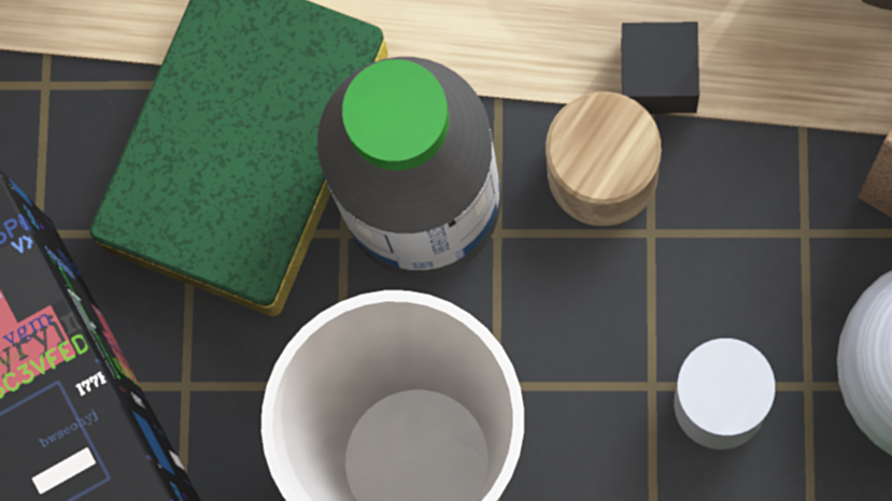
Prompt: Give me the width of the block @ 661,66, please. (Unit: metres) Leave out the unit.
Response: 0.025

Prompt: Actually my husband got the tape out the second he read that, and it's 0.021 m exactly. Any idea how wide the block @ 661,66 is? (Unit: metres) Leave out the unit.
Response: 0.021

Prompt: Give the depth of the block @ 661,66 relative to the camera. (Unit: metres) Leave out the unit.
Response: 0.733

